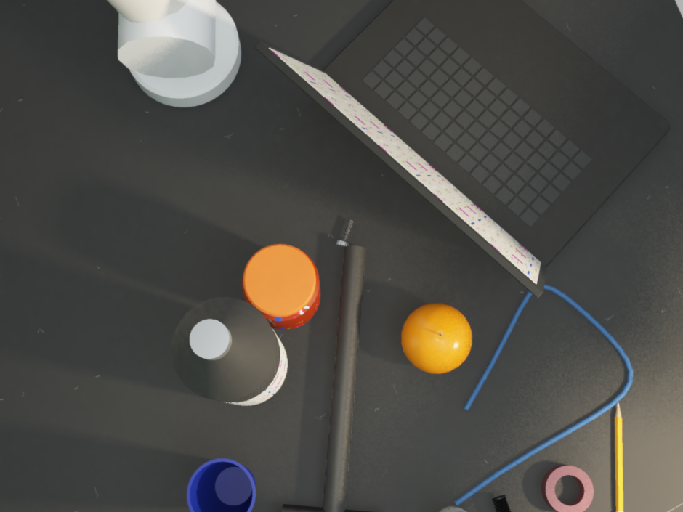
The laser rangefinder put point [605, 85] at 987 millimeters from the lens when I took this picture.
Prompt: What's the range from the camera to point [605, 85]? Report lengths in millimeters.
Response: 987 millimeters

